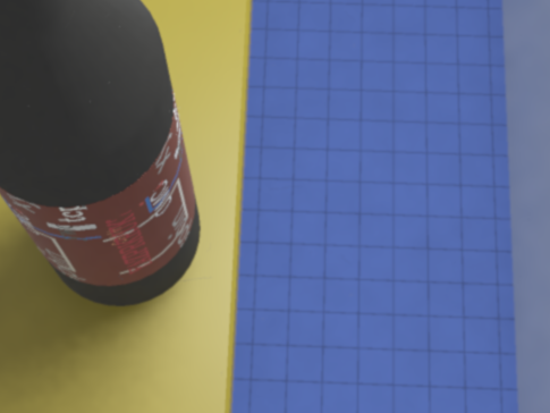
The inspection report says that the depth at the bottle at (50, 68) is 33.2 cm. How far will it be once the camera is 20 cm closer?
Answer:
13.2 cm
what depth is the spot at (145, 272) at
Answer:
50.1 cm
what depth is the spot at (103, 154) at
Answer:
36.5 cm
